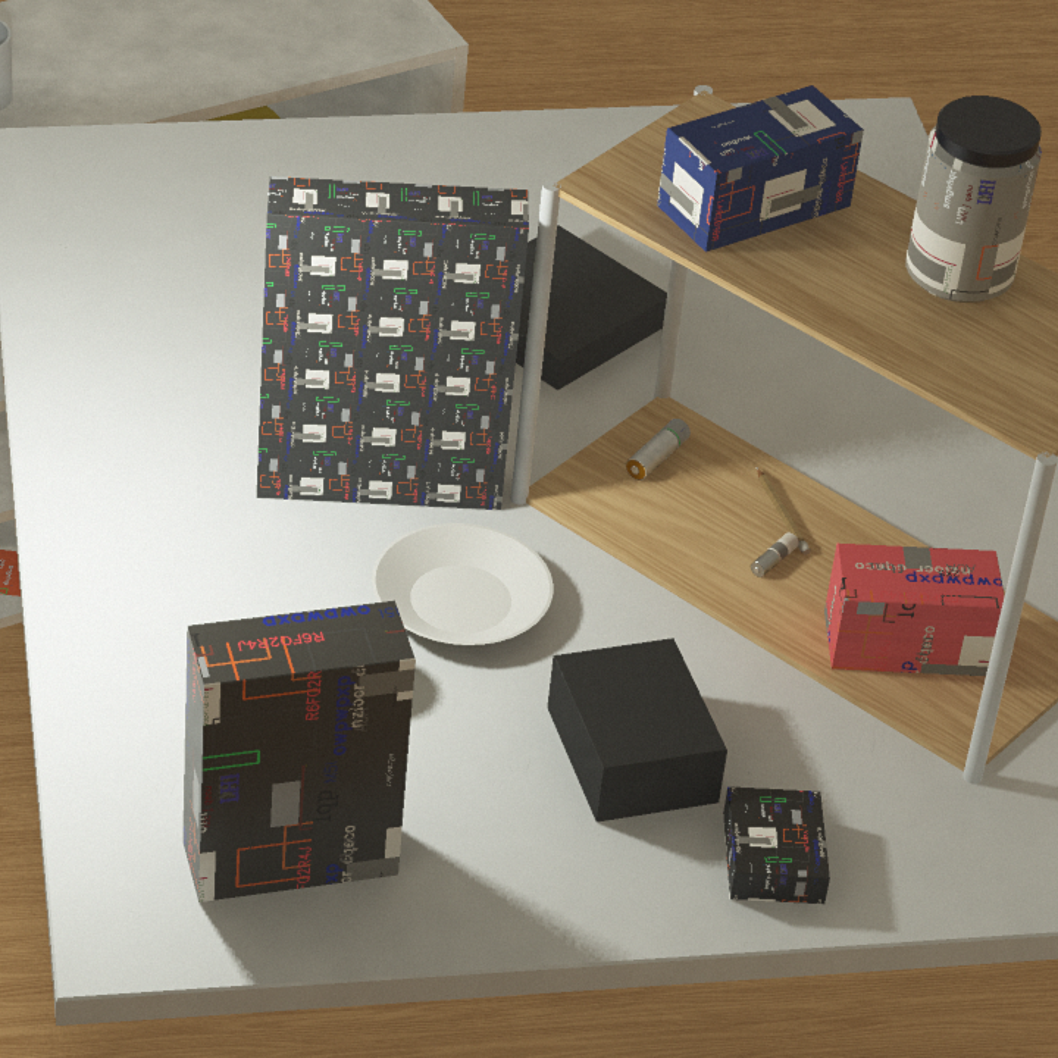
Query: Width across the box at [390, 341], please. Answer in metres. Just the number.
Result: 0.2
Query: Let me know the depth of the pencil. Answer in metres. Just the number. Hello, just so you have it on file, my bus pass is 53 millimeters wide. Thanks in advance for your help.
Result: 2.84
